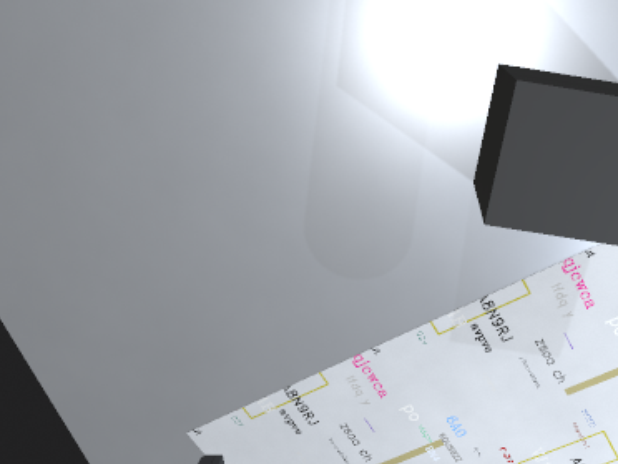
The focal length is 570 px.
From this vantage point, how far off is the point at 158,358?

I'd estimate 309 mm.

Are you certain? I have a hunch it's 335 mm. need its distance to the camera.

309 mm from the camera.

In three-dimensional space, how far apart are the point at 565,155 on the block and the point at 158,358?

Looks like 226 mm.

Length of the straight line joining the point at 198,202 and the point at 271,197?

Approximately 34 mm.

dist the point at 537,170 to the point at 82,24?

roughly 191 mm

